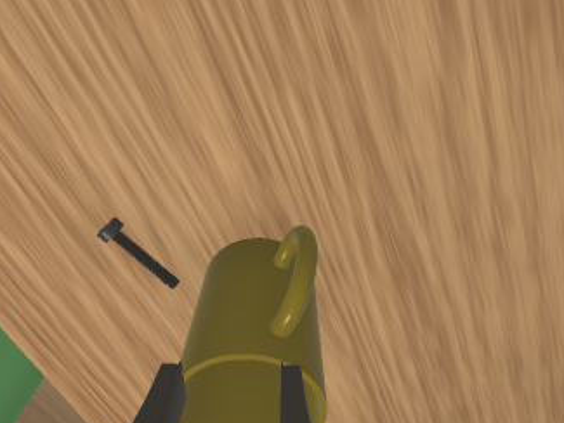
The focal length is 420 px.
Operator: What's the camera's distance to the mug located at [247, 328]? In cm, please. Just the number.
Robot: 18.8
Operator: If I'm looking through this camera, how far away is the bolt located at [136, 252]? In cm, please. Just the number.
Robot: 25.4
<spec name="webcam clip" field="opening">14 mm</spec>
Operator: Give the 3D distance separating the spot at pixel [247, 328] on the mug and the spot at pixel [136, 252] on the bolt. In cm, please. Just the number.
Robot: 10.2
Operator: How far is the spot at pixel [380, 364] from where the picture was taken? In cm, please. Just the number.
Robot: 30.8
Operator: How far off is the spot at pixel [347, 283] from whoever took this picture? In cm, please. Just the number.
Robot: 27.6
